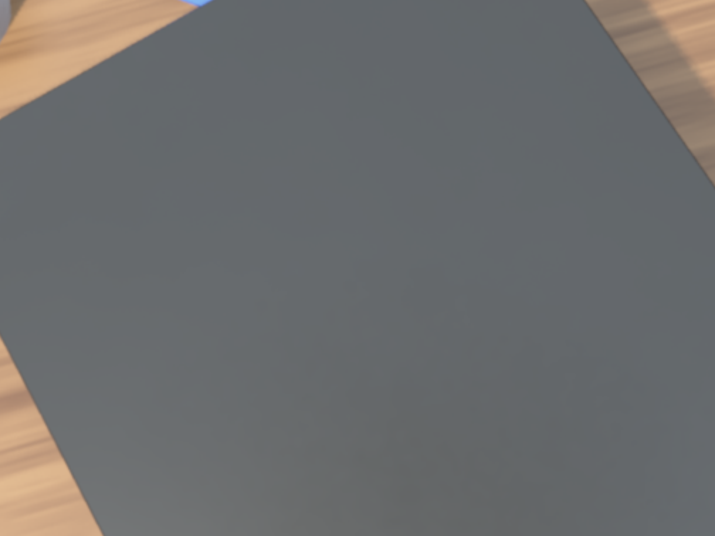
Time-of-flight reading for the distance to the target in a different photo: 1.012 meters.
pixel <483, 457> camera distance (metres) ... 0.285
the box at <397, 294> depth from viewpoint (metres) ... 0.295
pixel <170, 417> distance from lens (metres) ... 0.292
